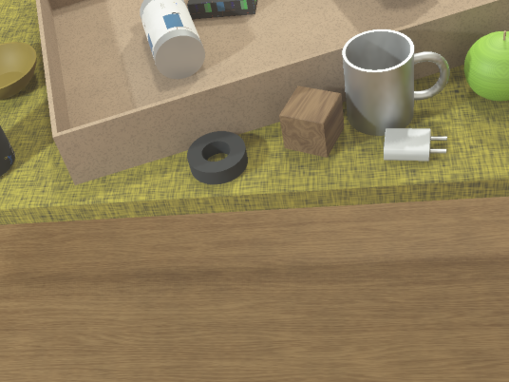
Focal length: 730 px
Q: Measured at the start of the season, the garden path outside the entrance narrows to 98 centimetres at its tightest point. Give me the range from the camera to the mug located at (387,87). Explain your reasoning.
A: Real size: about 10.9 cm
Edges: (345, 82), (446, 82)
Size in pixels = 446 - 345 = 101 px
Depth = focal length * real size / size in pixels = 730 * 10.9 / 101 = 78.8 cm
